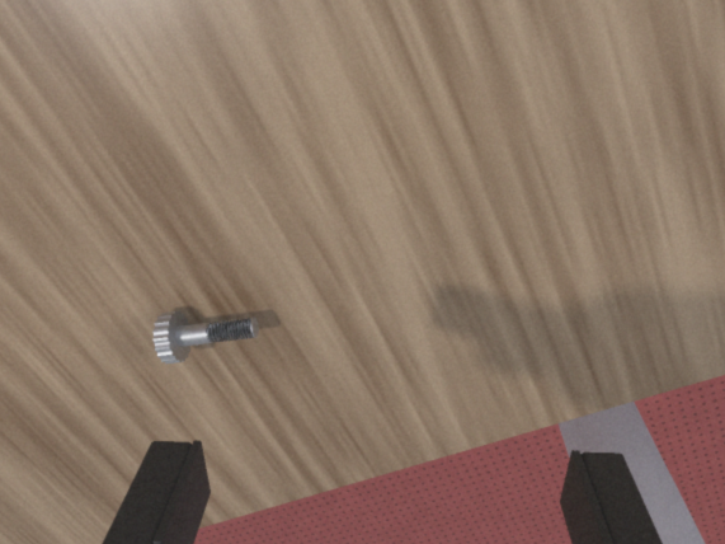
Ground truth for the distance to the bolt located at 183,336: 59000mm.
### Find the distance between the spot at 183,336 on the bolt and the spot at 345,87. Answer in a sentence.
I'd say 107mm.

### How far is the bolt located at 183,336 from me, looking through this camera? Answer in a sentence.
It looks closer to 214mm, so I'd double-check that 59000mm.

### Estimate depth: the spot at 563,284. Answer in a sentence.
The depth is 208mm.

